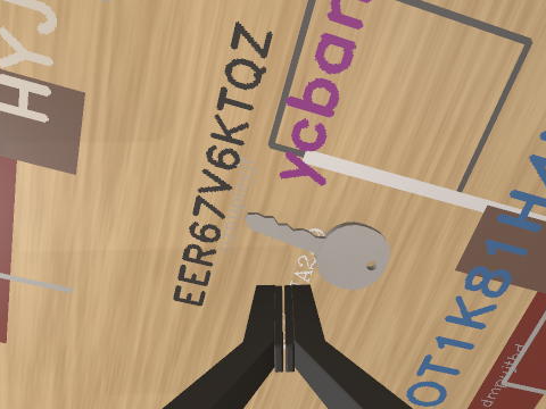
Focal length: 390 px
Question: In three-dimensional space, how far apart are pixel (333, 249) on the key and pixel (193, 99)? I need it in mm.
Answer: Roughly 69 mm in a straight line.

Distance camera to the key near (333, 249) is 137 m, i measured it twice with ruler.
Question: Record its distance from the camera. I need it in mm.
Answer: 137 m can't be right. It looks like about 137 mm.

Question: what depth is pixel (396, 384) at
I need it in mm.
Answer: Close to 164 mm.

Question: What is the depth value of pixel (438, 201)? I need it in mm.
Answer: Around 135 mm.

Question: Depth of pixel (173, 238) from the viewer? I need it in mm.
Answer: Close to 138 mm.

